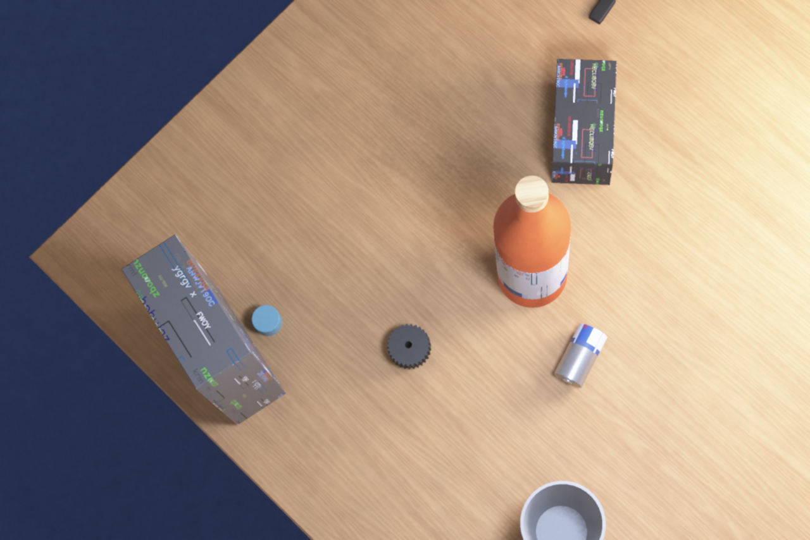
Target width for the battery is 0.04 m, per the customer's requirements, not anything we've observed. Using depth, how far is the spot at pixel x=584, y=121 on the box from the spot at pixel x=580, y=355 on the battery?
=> approx. 0.25 m
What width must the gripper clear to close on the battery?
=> approx. 0.03 m
